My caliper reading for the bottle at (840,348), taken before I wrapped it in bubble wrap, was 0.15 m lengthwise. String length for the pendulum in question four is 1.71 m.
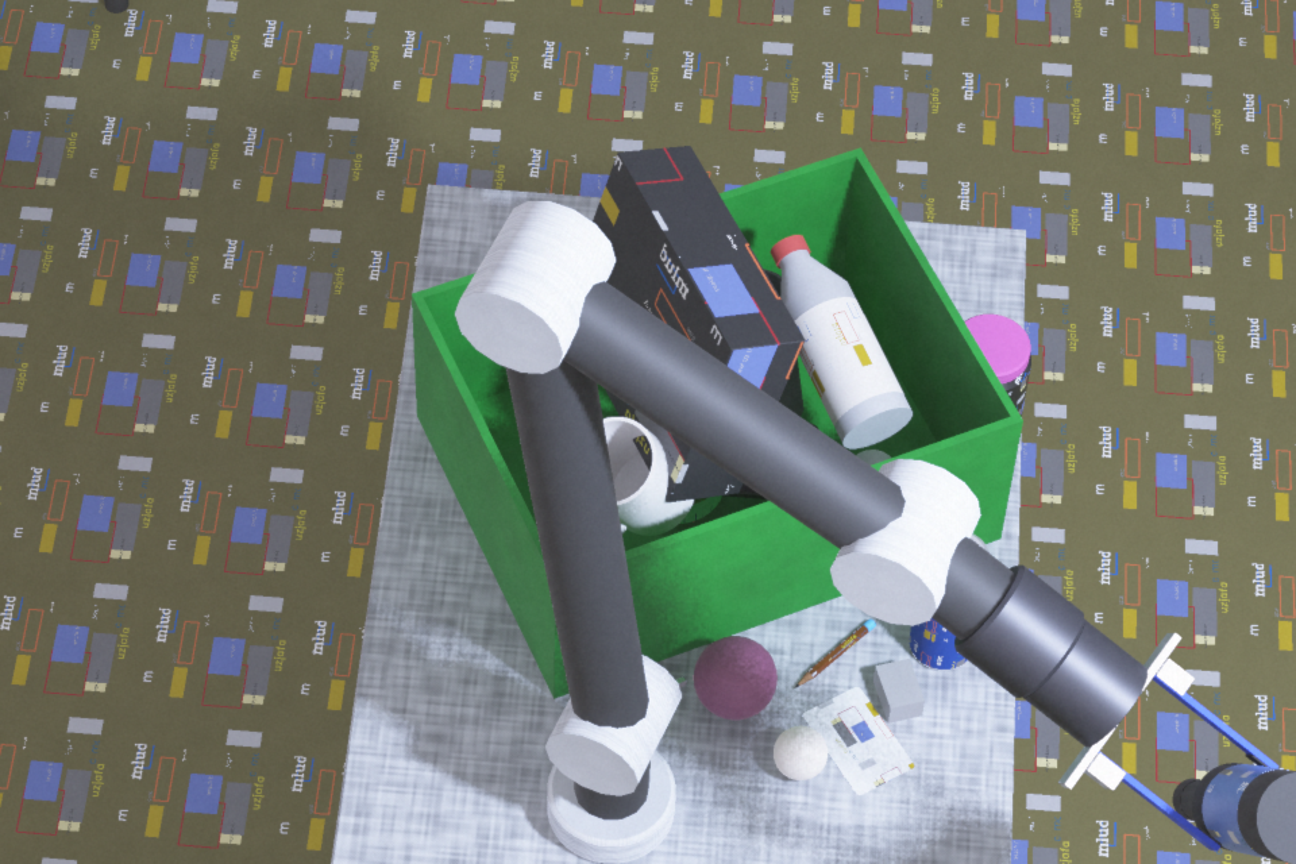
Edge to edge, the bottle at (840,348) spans 0.05 m.
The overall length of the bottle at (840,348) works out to 0.15 m.
